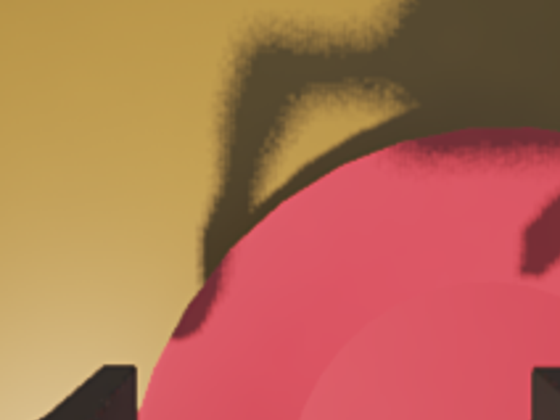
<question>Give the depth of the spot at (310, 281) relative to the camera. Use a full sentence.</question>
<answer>The spot at (310, 281) has a depth from the camera of 0.192 m.</answer>
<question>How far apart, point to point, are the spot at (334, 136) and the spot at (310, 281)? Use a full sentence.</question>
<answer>In the real scene, the spot at (334, 136) and the spot at (310, 281) are separated by 0.051 m, point to point.</answer>
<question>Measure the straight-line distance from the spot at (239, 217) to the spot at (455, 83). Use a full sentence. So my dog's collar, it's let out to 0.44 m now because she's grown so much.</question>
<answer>As the crow flies, the spot at (239, 217) to the spot at (455, 83) is 0.089 m.</answer>
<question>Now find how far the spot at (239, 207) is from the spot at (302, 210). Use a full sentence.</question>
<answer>Taking depth into account, the spot at (302, 210) and the spot at (239, 207) are 0.03 m apart.</answer>
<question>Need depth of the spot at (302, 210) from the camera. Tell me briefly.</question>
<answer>The spot at (302, 210) is at a depth of 0.182 m.</answer>
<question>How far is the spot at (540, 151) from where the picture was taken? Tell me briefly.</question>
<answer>The depth of the spot at (540, 151) is 0.189 m.</answer>
